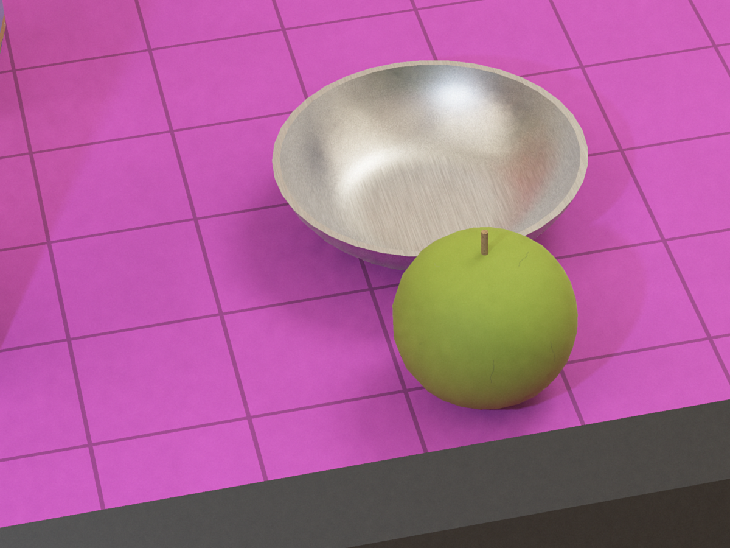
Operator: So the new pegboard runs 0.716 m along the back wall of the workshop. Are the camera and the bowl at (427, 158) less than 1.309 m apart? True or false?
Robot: True.
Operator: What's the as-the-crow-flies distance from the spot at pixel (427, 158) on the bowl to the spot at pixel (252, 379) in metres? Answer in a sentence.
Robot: In the real scene, the spot at pixel (427, 158) on the bowl and the spot at pixel (252, 379) are separated by 0.144 m, point to point.
